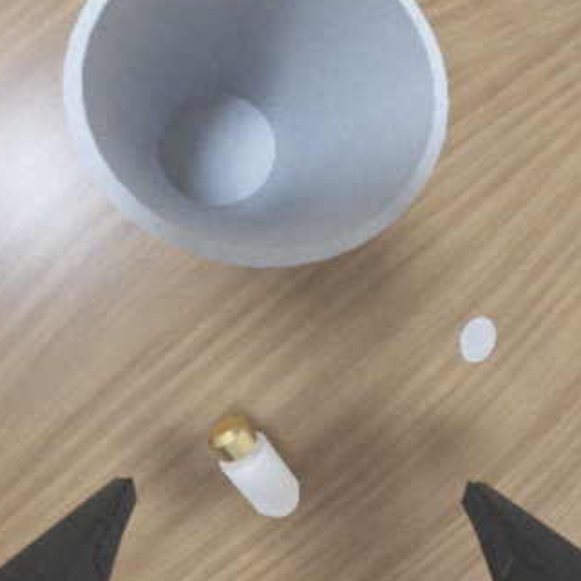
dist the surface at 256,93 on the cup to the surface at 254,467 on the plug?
Somewhere around 0.137 meters.

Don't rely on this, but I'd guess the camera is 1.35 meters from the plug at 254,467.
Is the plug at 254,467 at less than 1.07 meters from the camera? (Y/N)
Y

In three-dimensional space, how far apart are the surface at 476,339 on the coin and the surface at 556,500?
~0.183 meters

